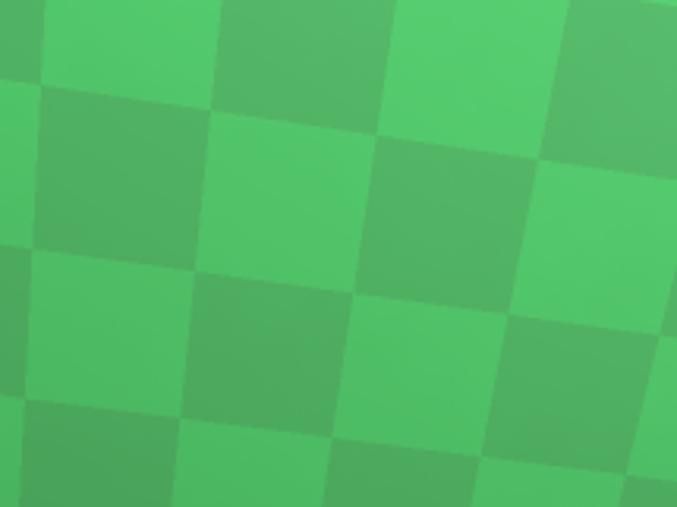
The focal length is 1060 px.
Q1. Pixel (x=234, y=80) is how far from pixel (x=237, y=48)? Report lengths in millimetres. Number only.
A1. 9

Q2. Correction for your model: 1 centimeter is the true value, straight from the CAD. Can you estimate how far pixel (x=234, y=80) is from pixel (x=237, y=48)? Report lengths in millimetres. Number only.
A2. 10

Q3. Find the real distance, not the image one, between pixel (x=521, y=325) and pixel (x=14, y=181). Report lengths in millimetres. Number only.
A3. 179

